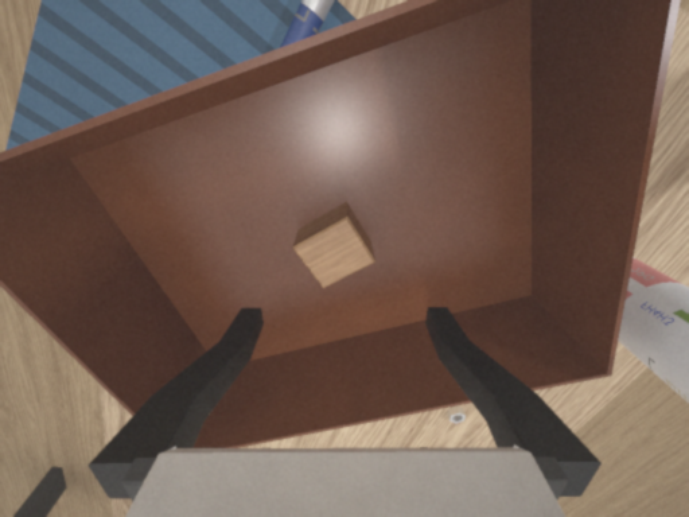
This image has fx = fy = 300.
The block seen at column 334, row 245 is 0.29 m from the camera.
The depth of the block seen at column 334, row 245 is 0.29 m.
